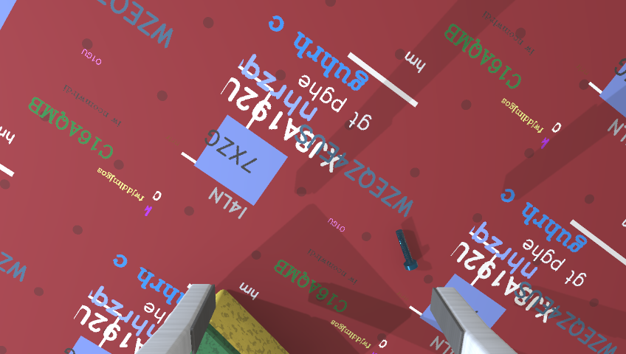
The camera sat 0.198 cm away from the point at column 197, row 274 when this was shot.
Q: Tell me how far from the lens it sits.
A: That 0.198 cm doesn't fit this picture. I'd estimate 0.198 meters.
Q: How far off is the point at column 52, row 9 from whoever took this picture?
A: approx. 0.175 meters
